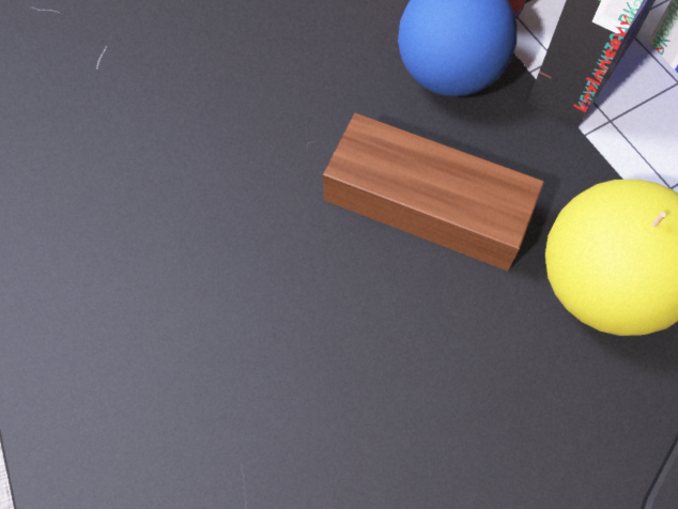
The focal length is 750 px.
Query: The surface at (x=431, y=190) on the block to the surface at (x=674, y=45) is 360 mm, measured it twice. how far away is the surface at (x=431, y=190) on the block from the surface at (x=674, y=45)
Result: 360 mm.
